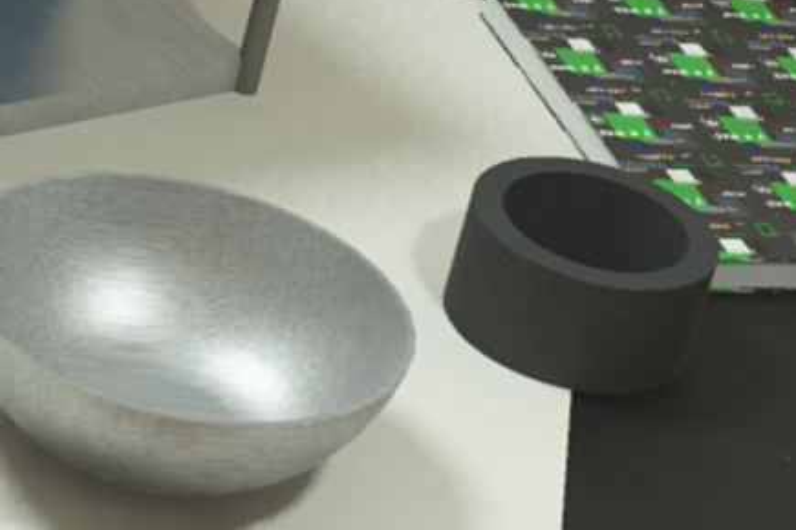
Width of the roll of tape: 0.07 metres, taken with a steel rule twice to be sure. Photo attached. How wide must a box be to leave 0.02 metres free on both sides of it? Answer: 0.11 metres
